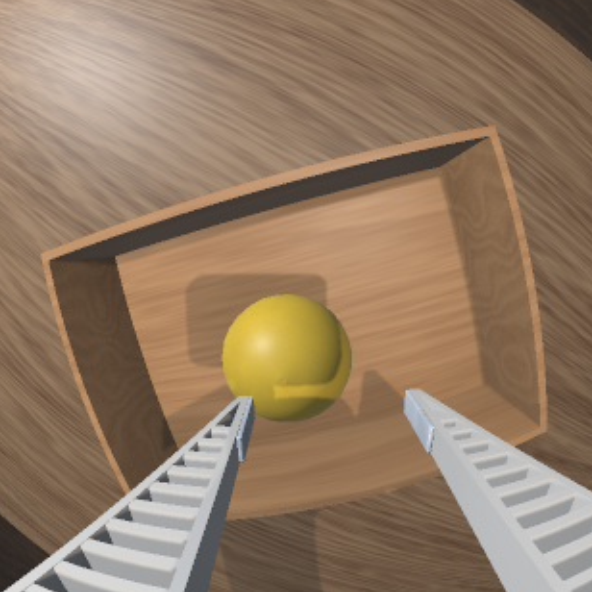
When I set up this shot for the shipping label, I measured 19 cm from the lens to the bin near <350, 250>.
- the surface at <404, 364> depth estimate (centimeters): 19.7
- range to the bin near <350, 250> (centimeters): 19
